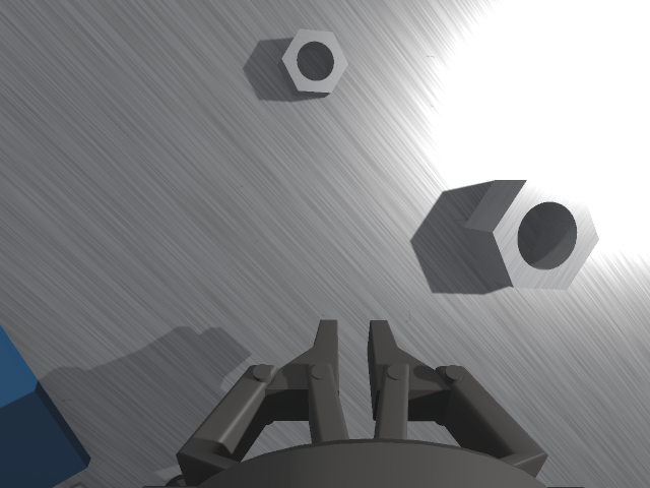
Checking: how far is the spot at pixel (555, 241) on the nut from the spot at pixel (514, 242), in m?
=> I get 0.027 metres.
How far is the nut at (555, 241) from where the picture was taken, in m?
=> About 0.193 metres from the camera.
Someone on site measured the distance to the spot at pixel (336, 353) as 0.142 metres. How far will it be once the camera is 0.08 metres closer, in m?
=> That would be 0.062 metres.
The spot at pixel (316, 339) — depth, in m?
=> The camera is 0.146 metres from the spot at pixel (316, 339).
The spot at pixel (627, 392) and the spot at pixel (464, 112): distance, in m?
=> 0.15 metres
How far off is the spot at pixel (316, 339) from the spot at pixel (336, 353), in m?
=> It comes to 0.008 metres.
